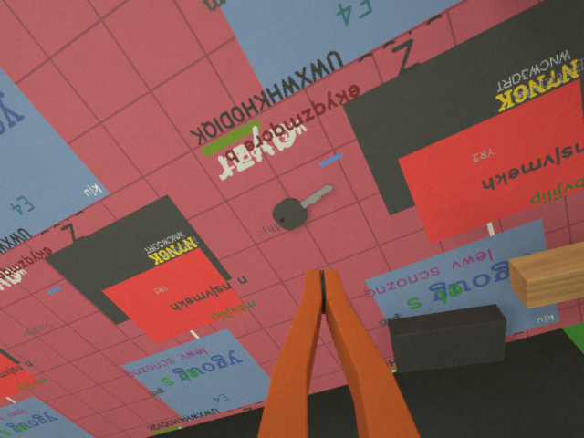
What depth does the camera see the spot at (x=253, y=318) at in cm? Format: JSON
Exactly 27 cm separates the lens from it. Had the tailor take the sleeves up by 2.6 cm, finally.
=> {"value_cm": 27}
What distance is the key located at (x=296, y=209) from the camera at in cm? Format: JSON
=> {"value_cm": 21.3}
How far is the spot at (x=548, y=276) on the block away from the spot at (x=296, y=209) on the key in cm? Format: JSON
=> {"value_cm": 16.6}
